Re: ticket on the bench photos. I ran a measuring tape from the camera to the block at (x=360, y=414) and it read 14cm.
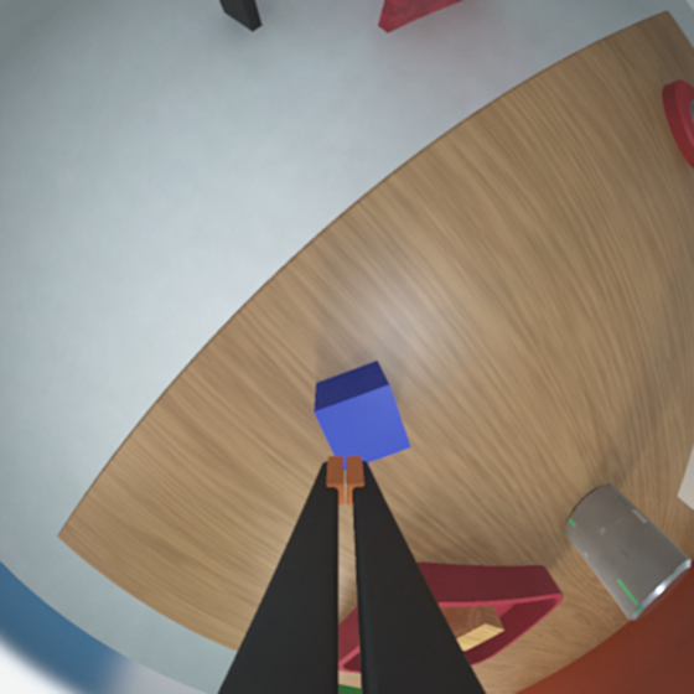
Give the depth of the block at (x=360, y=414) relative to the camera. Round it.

14cm.

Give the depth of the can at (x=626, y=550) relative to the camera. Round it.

Roughly 15cm.

